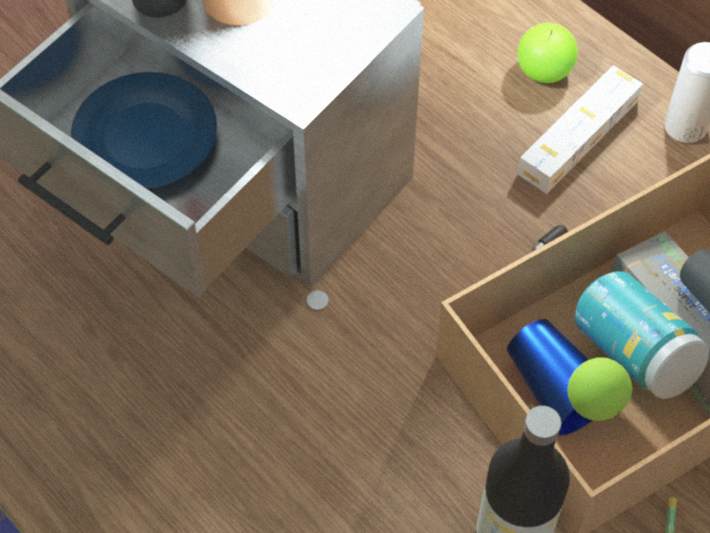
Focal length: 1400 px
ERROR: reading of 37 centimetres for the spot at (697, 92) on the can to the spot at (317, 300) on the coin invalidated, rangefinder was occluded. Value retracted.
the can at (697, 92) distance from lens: 166 centimetres
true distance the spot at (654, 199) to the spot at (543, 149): 17 centimetres
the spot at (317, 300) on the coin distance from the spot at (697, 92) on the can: 51 centimetres
